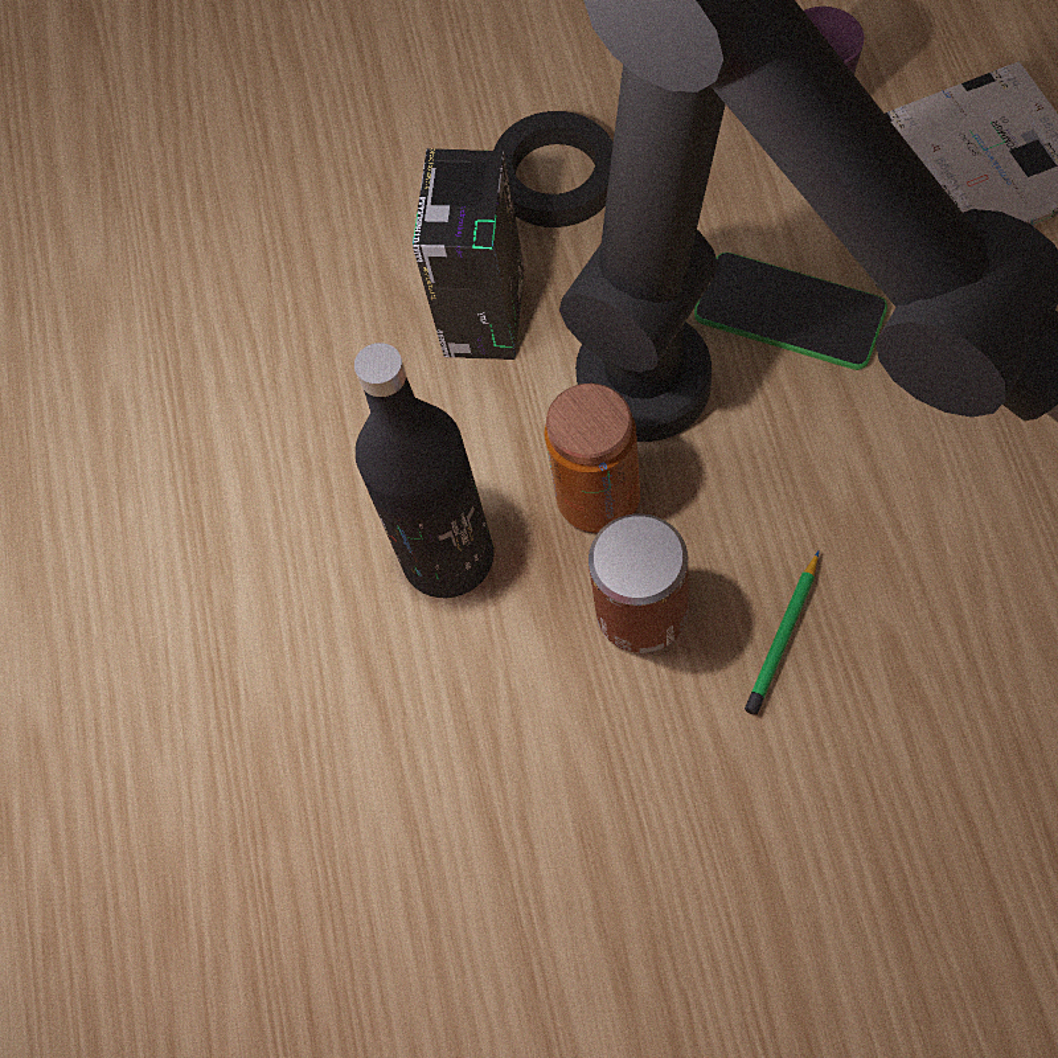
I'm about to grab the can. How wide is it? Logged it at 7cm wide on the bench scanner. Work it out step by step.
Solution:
Actual size ≈ 7.0 cm (from the question)
There's nothing to calculate: the width is 7.0 cm.
